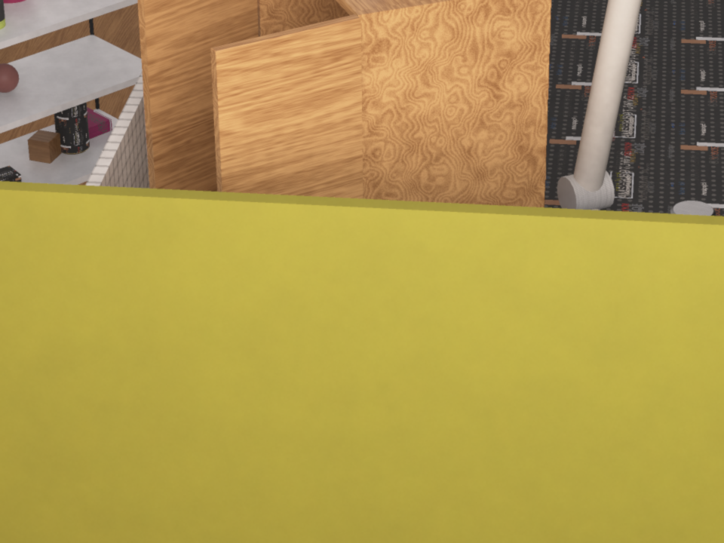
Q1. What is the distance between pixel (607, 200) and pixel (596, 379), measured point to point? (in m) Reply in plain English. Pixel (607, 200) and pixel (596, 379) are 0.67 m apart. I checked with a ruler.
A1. From pixel (607, 200) to pixel (596, 379) it is 0.67 m.

